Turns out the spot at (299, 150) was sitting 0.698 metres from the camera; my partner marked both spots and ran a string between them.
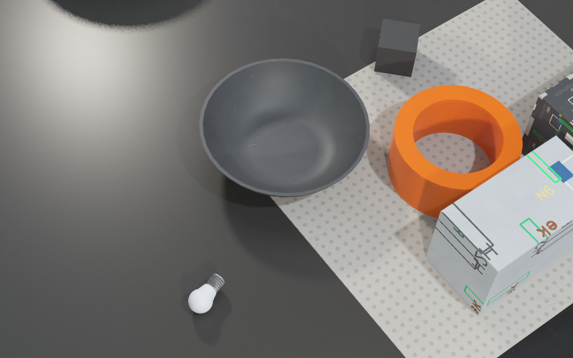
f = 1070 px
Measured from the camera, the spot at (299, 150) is 0.698 metres away.
